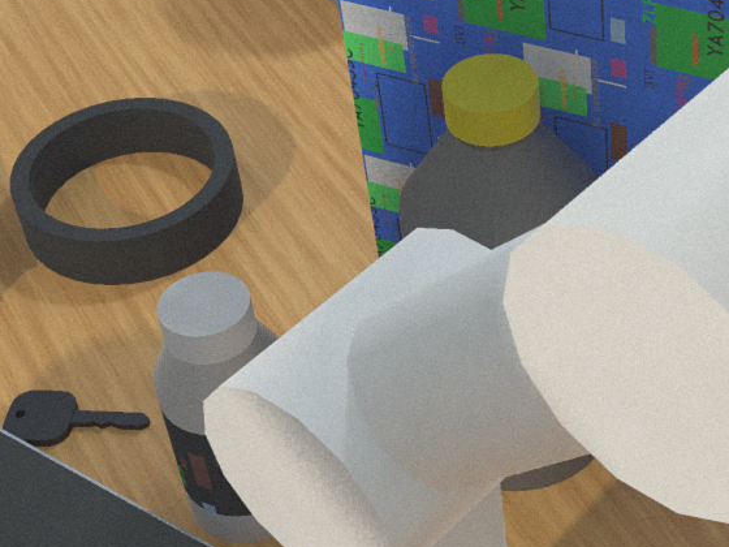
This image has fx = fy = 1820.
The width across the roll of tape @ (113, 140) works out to 89 mm.
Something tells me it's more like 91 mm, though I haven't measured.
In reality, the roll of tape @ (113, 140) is 89 mm wide.
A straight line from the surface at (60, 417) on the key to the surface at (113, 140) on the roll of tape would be 156 mm long.
